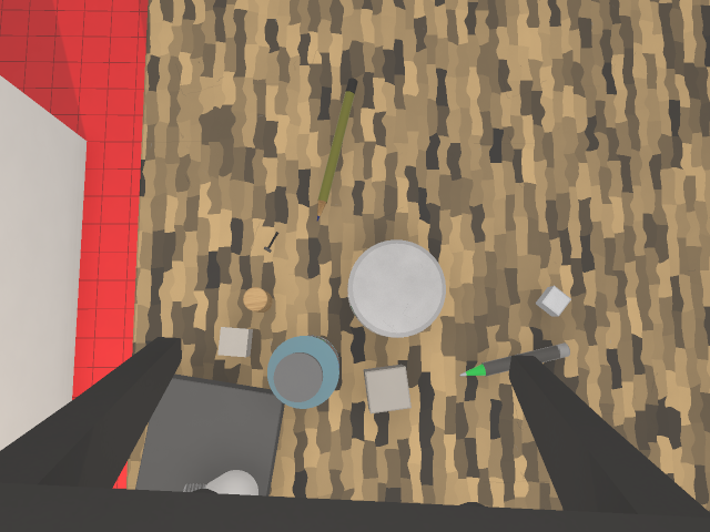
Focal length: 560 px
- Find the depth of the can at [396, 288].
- approx. 48cm
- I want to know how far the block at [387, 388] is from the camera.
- approx. 47cm
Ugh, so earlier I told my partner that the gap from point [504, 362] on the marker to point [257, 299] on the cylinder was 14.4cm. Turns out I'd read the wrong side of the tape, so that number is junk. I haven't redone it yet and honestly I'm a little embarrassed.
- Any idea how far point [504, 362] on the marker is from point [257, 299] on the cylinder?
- approx. 22.4cm
